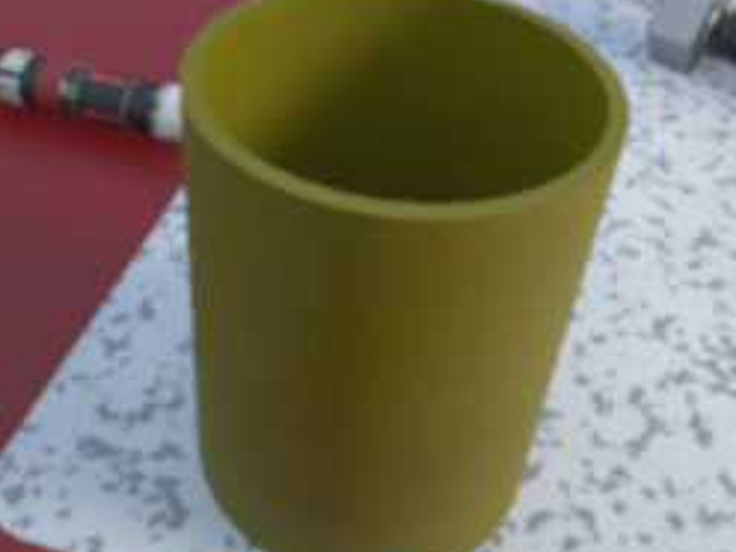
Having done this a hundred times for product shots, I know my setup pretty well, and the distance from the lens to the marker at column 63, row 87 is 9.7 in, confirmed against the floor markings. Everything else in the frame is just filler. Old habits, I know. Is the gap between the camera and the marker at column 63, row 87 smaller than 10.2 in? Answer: Yes
